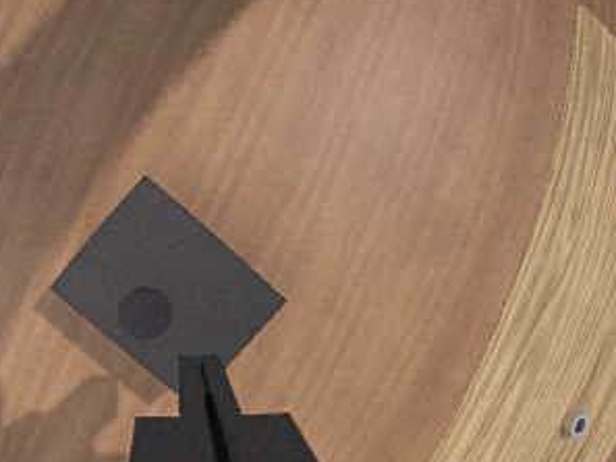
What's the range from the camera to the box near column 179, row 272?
195 millimetres

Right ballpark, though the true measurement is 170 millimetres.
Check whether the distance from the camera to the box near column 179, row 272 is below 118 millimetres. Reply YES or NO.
NO

